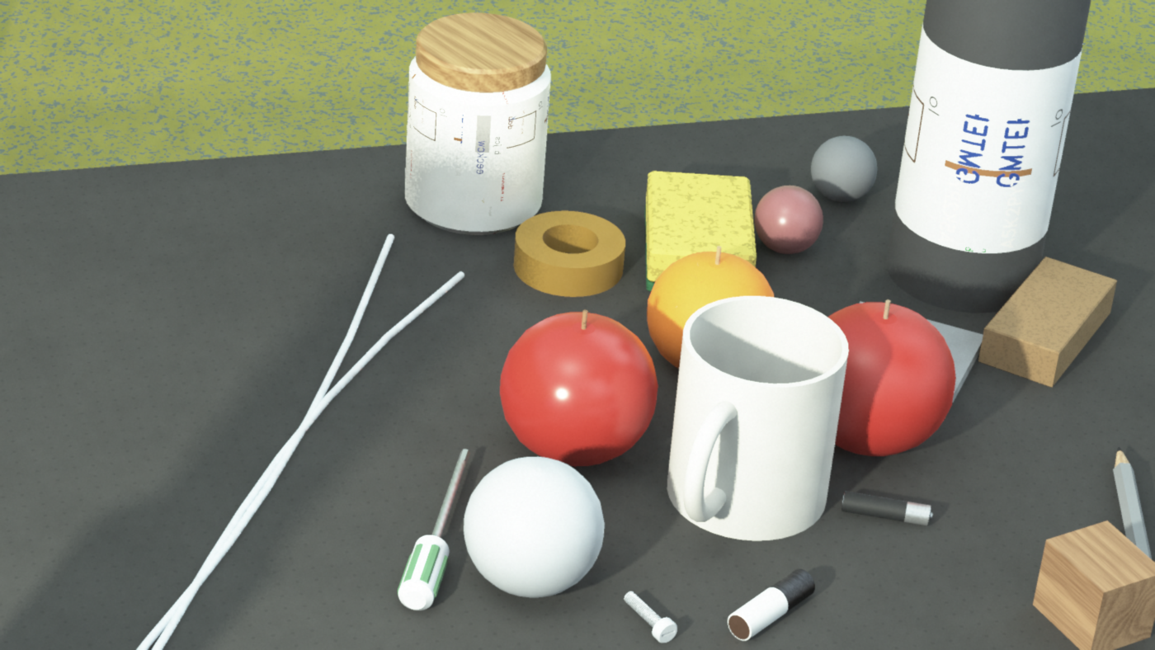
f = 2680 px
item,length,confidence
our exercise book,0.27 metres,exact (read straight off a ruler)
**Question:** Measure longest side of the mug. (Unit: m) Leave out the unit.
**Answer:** 0.12

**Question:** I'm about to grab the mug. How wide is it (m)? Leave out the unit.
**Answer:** 0.08

